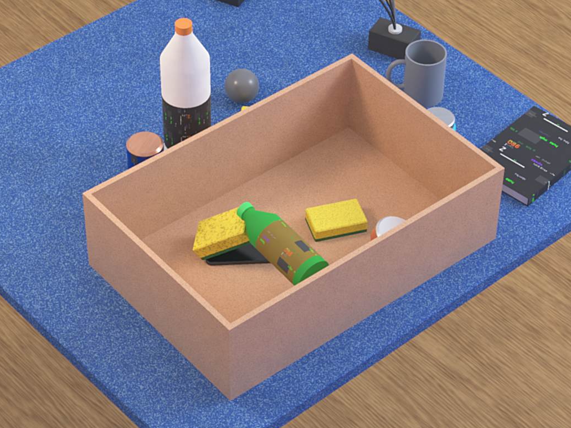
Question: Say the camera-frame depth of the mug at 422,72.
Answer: 3.41 m

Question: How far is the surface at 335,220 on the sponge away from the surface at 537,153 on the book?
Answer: 0.43 m

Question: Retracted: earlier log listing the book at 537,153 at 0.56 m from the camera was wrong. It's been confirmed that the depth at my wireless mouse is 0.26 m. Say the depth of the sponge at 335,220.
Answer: 3.2 m

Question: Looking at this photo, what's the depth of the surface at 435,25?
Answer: 5.17 m

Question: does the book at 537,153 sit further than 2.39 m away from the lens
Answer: Yes

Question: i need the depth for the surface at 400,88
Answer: 3.47 m

